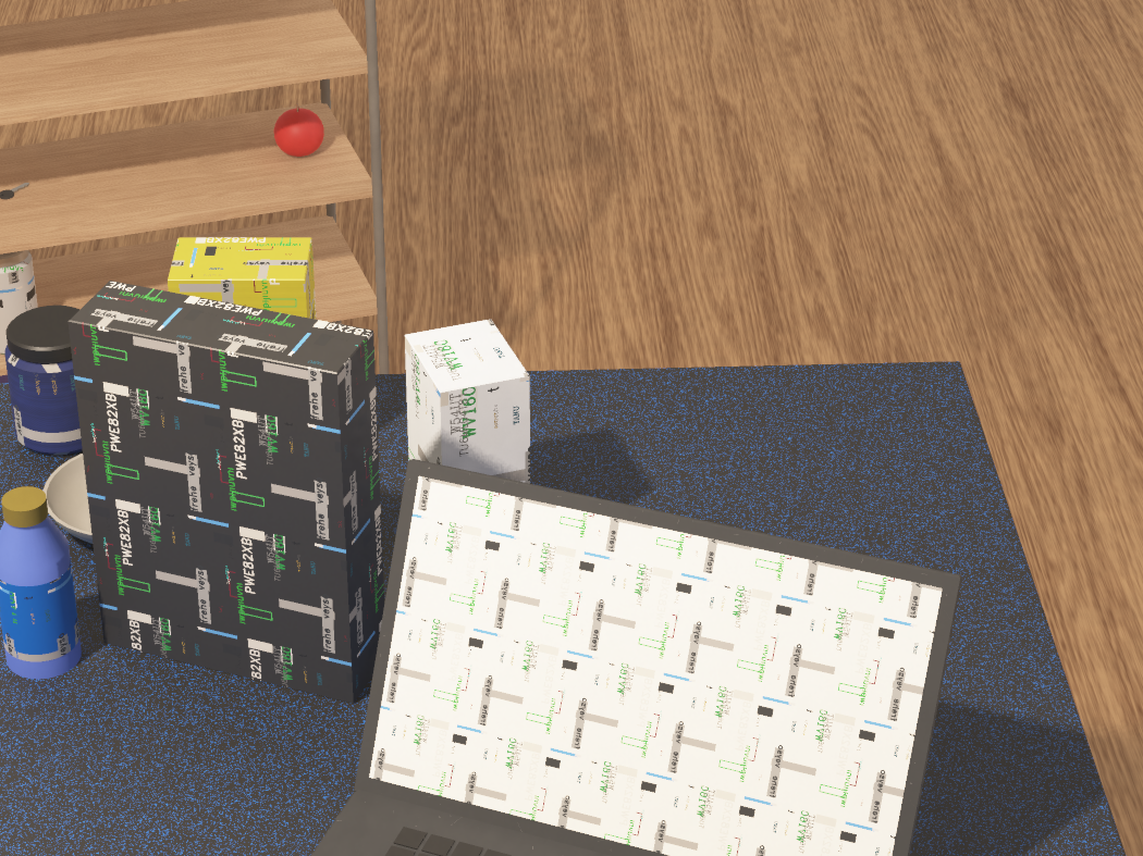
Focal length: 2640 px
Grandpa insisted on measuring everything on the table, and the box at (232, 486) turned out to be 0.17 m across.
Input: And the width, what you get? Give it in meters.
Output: 0.17 m
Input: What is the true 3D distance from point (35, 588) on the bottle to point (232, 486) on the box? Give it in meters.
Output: ~0.14 m
